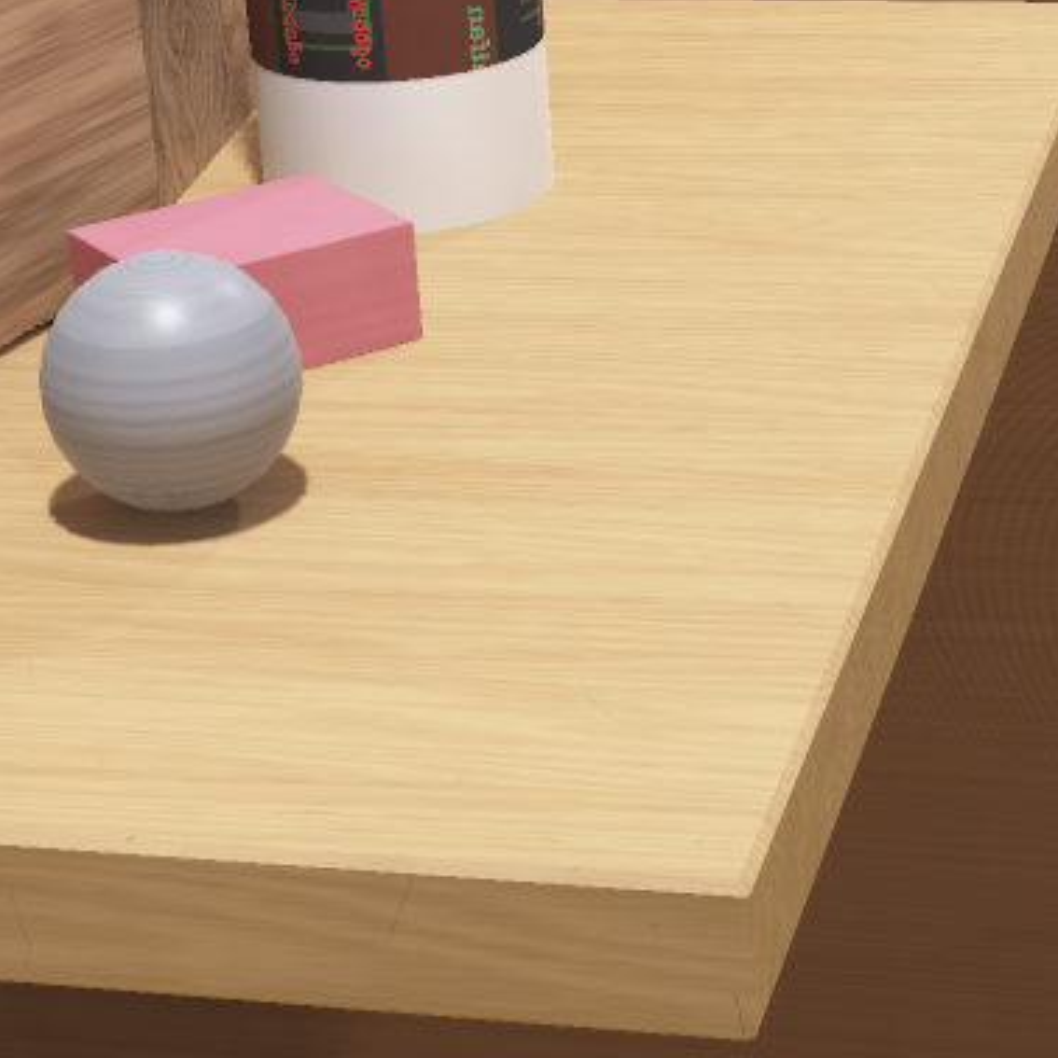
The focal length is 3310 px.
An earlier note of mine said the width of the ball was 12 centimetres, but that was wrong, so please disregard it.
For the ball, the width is 5.1 centimetres.
